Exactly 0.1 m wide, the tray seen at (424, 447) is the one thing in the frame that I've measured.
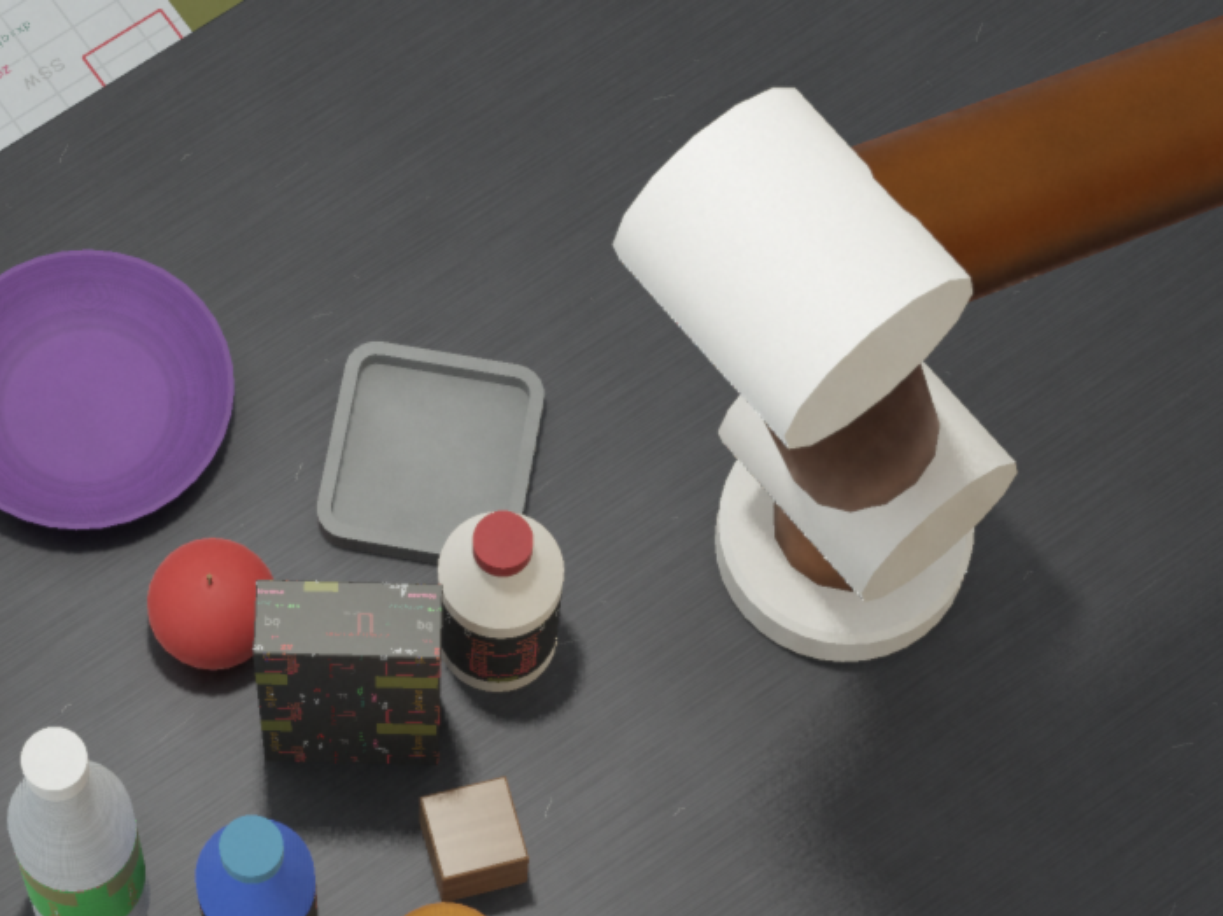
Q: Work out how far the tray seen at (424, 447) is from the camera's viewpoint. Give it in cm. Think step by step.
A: Actual size: about 10.0 cm (your figure)
Edges: (332, 438), (530, 473)
Size in pixels = sqrt((530 - 332)^2 + (473 - 438)^2) = 201 px
Focal length: about 4010 px
Depth = focal length * actual size / size in pixels = 4010 * 10.0 / 201 = 199.5 cm
